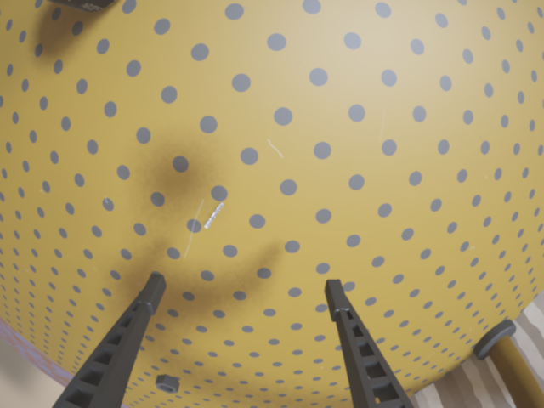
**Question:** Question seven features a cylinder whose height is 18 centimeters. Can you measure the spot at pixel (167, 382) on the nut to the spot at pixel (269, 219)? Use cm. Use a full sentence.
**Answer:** As the crow flies, the spot at pixel (167, 382) on the nut to the spot at pixel (269, 219) is 30.3 centimeters.

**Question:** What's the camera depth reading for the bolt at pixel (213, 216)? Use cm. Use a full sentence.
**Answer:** Seen from the camera, the bolt at pixel (213, 216) lies at a depth of 19.2 centimeters.

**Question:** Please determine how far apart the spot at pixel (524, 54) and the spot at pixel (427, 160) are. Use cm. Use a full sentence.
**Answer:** Between the spot at pixel (524, 54) and the spot at pixel (427, 160), the distance is 16.4 centimeters.

